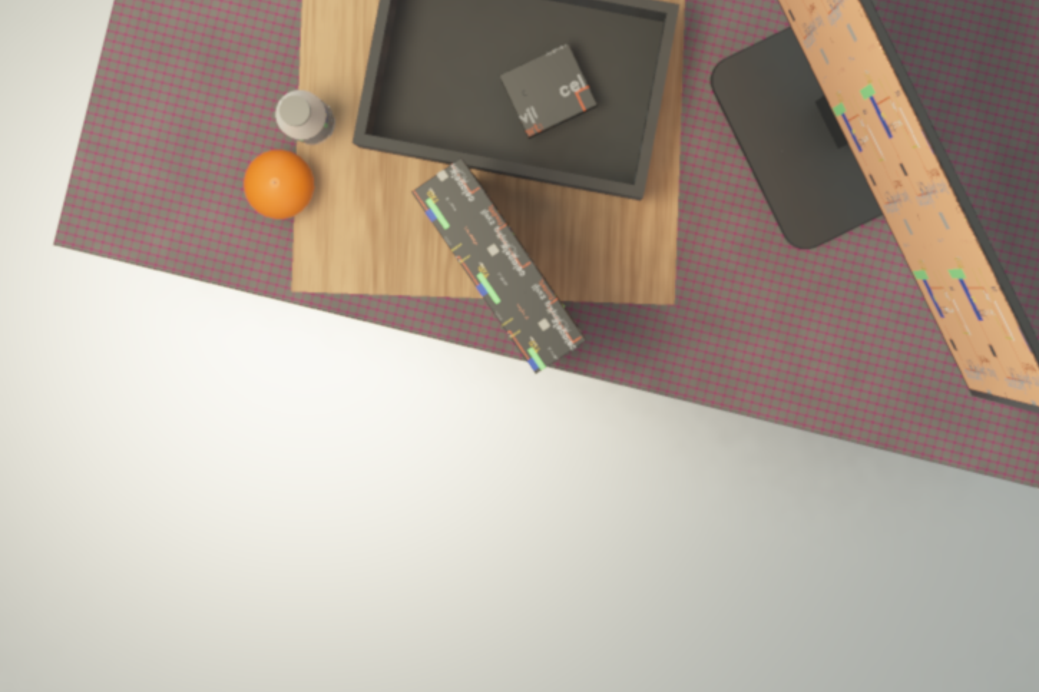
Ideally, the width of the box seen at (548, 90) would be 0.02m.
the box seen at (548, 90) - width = 0.08m
